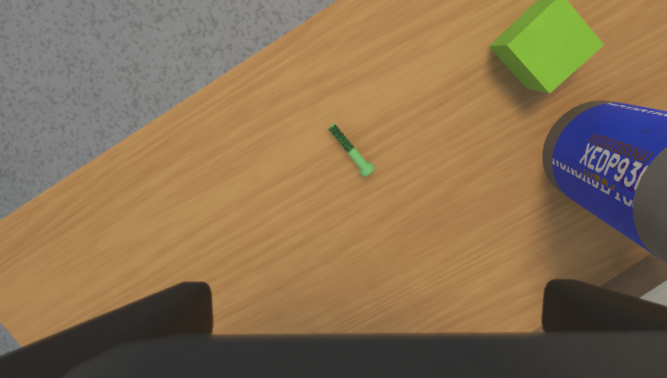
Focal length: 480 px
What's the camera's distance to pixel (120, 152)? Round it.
about 30 cm
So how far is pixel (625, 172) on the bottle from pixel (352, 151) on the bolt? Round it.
about 14 cm
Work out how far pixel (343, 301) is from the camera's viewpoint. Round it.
about 32 cm
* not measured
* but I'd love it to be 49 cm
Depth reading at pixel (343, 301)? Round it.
about 32 cm
